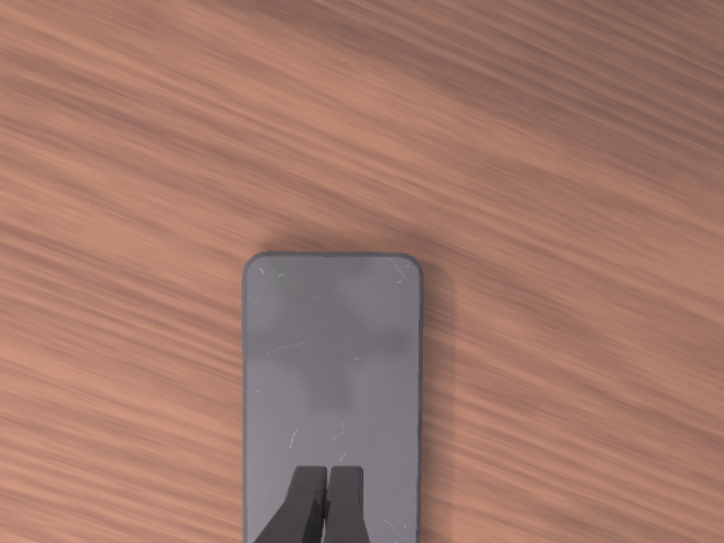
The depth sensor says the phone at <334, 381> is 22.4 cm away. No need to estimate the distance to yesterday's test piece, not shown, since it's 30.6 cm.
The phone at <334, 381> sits 22.4 cm from the camera.
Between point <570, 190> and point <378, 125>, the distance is 10.2 cm.
